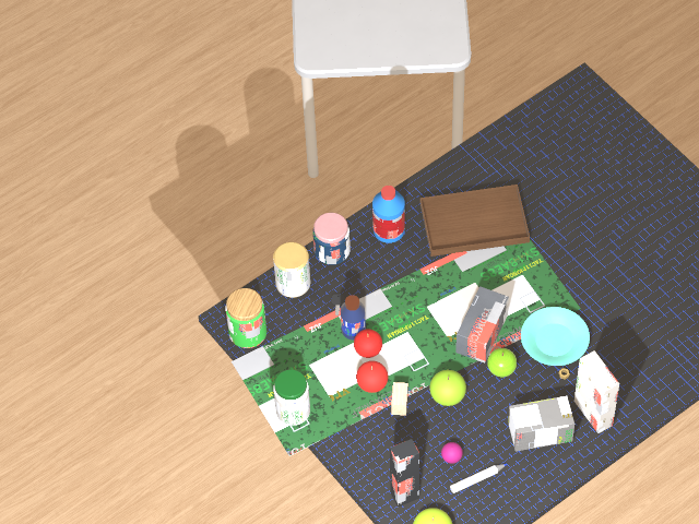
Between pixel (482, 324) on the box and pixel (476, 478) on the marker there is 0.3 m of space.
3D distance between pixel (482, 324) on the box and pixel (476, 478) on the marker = 0.3 m.
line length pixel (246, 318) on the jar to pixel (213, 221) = 1.1 m.
